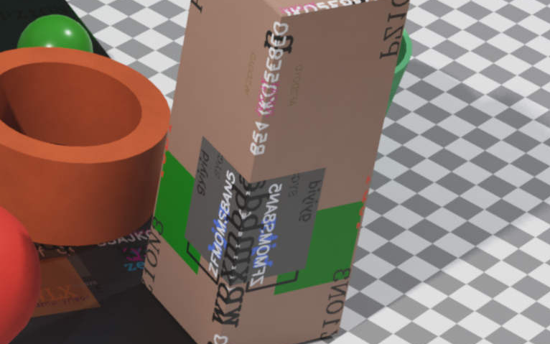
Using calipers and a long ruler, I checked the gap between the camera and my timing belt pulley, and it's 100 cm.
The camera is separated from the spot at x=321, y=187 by 148 cm.
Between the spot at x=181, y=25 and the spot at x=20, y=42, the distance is 13 cm.
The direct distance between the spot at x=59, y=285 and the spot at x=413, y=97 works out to 28 cm.
